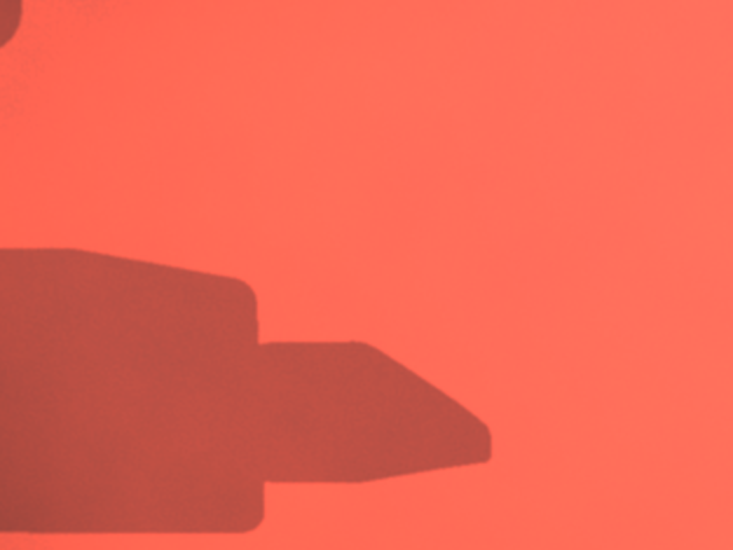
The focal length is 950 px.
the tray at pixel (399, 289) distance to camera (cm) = 16.1
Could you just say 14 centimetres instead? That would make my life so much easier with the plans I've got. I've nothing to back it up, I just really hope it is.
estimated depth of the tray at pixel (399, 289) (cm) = 16.1
